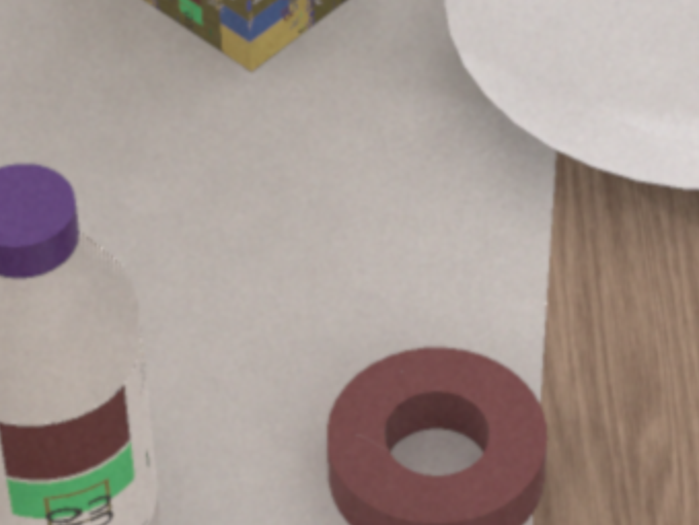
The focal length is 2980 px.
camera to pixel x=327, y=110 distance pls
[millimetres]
1024 millimeters

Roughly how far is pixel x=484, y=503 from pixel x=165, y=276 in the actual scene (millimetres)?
147 millimeters

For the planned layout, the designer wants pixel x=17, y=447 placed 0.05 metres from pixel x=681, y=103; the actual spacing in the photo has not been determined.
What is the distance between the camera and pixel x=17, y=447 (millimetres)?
837 millimeters

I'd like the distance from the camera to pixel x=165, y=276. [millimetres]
976 millimeters

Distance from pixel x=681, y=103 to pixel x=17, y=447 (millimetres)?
294 millimeters

